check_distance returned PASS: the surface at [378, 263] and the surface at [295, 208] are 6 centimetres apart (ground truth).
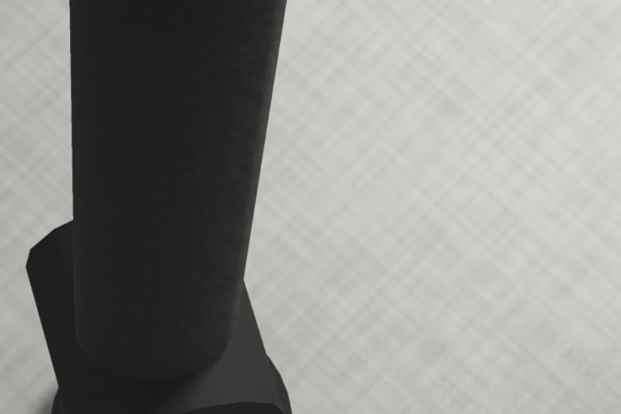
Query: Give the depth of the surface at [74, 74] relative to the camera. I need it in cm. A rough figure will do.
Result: 100
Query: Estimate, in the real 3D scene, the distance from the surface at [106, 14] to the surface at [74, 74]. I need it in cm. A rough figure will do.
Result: 9
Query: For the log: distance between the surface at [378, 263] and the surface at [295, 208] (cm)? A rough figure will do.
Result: 6
